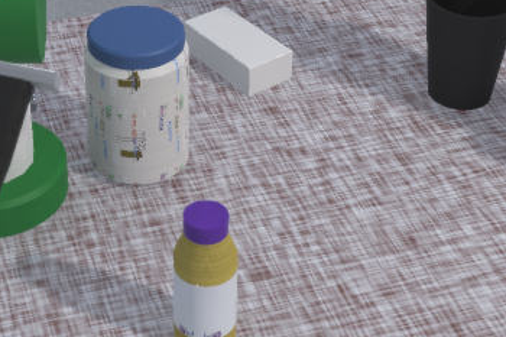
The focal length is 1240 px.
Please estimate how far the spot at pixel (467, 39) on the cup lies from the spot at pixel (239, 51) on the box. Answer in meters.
0.201 m
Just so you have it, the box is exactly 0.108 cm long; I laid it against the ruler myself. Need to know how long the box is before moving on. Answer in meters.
That 0.108 cm doesn't fit this picture. I'd estimate 0.108 m.
